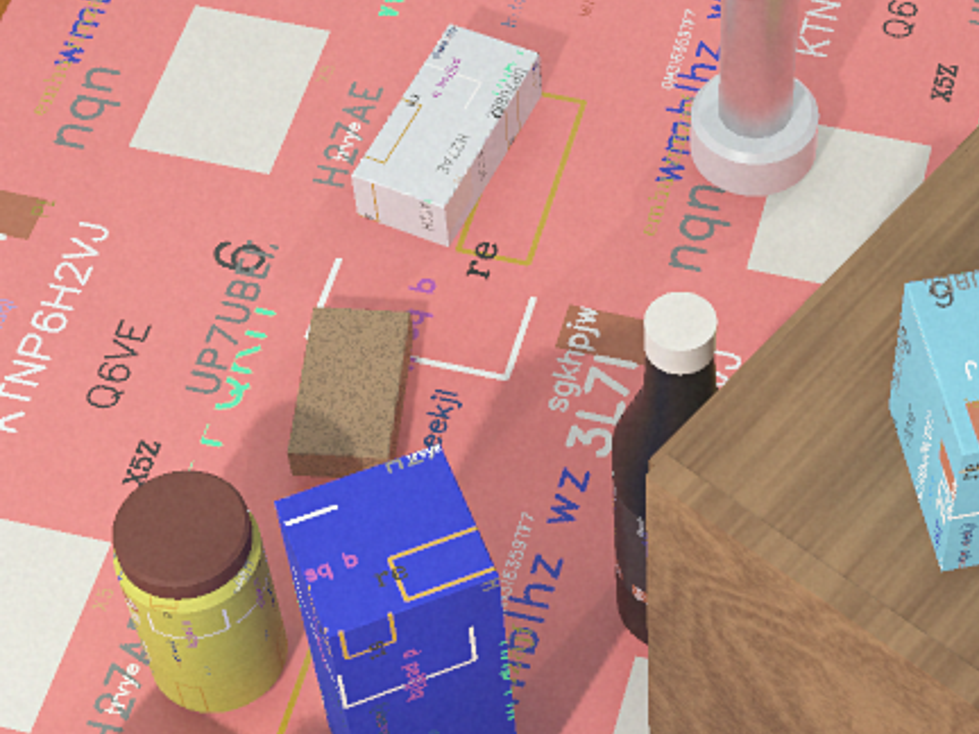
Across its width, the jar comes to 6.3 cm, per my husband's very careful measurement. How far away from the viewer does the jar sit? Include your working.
Physical span = 6.3 cm, as given
Edges: (130, 609), (268, 573)
Apparent span = √((268 − 130)² + (609 − 573)²) = 143 px
Focal length ≈ 2540 px
Distance = focal length × physical span ÷ apparent span = 2540 × 6.3 ÷ 143 = 111.9 cm
